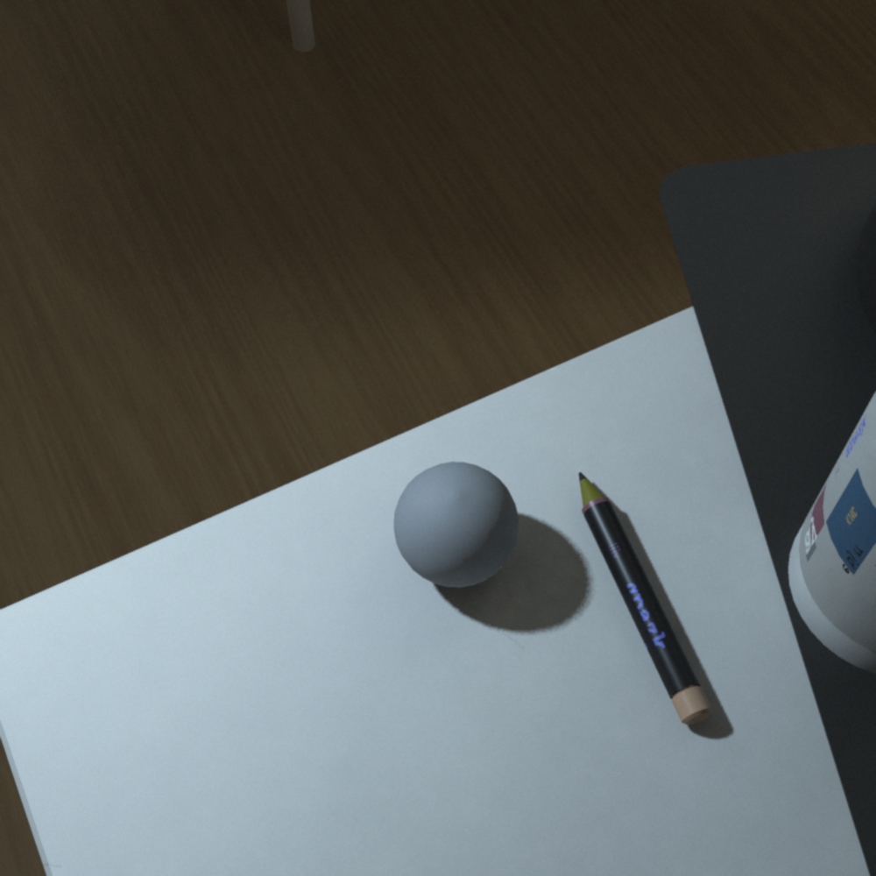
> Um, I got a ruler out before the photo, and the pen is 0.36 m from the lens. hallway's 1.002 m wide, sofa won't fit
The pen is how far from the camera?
0.36 m.
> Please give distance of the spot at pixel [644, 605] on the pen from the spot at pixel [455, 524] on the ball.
Roughly 0.061 m.
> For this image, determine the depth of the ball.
Roughly 0.345 m.
